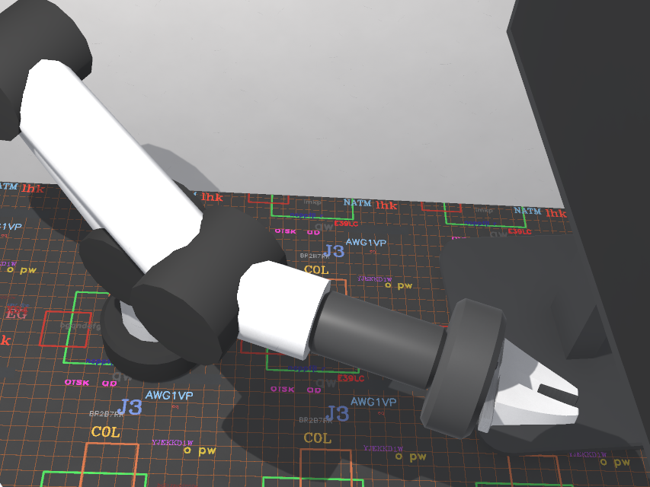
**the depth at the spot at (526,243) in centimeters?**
around 90 cm

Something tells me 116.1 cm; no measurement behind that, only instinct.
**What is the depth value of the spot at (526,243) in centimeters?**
around 90 cm

